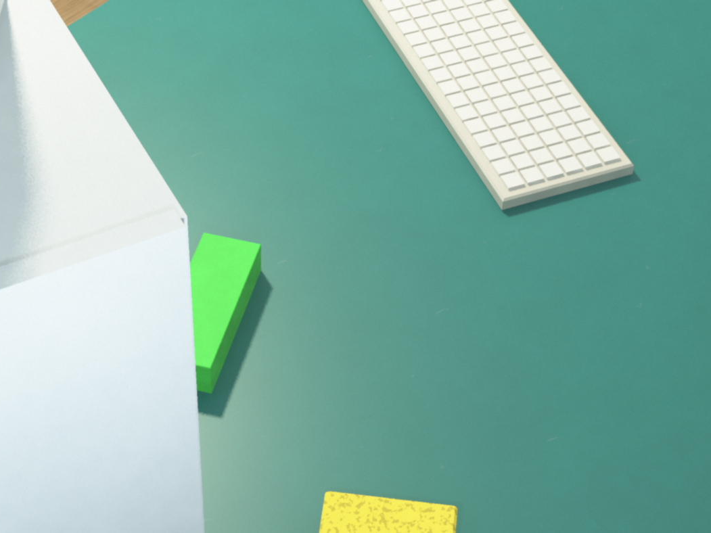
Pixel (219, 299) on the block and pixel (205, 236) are 7.3 cm apart.
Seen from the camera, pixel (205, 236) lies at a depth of 139.1 cm.
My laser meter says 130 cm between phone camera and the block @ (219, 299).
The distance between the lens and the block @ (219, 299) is 130 cm.
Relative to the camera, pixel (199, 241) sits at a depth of 134.3 cm.
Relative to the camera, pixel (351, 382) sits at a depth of 128.7 cm.
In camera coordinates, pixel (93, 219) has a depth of 71.7 cm.
